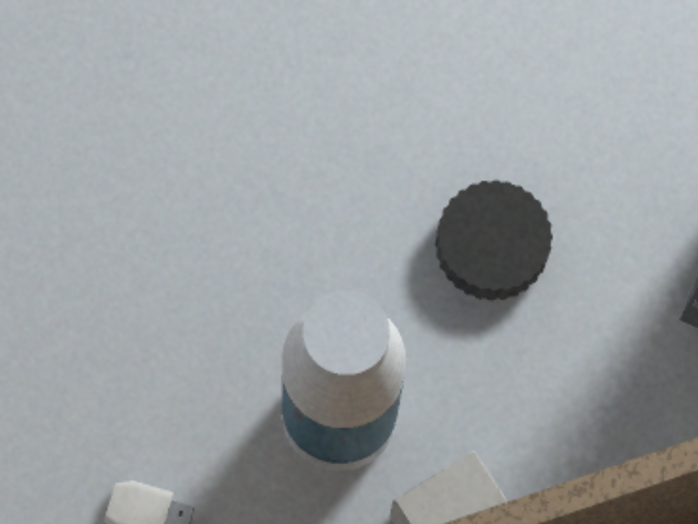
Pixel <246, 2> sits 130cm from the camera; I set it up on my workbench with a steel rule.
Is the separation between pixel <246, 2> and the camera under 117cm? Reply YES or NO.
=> NO
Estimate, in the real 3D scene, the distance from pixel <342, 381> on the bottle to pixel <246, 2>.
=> ~25.8cm
